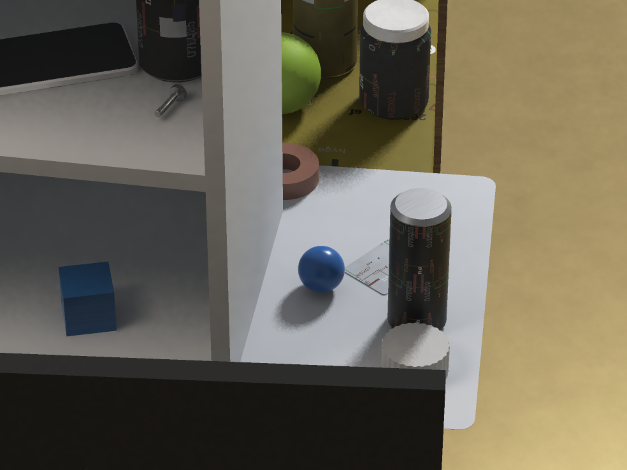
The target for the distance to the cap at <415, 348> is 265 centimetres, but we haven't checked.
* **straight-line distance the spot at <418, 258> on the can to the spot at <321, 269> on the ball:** 12 centimetres.
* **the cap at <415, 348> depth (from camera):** 206 centimetres.
